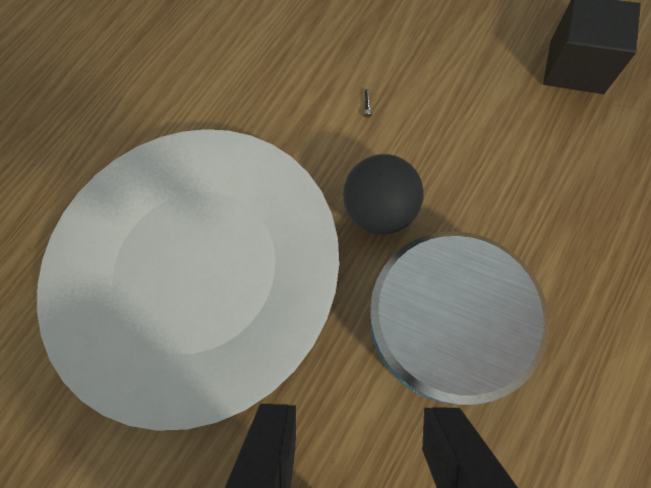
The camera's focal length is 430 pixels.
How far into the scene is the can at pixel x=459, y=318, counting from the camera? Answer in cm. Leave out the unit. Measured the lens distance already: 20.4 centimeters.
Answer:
20.4
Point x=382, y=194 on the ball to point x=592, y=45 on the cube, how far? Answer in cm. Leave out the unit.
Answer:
15.4
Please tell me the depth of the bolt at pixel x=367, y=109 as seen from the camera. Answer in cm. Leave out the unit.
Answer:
28.5
